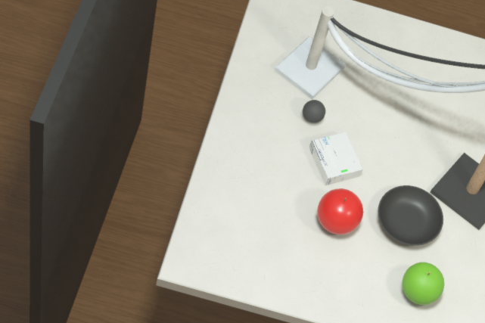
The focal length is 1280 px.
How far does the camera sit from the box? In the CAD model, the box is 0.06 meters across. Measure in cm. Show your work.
Actual size ≈ 6.0 cm (given)
Edges: (317, 166), (353, 150)
Size in the image = √((353 - 317)² + (166 - 150)²) = 39 px
Distance = focal length · actual size / size in the image = 1280 · 6.0 / 39 = 196.9 cm
